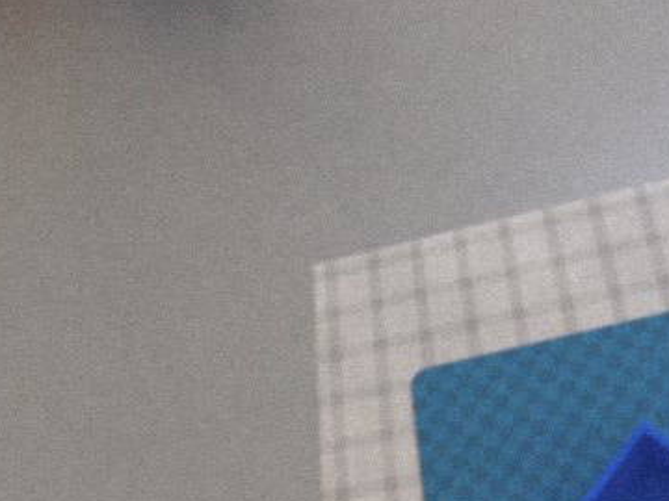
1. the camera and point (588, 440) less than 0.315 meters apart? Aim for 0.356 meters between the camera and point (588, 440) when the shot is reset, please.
No
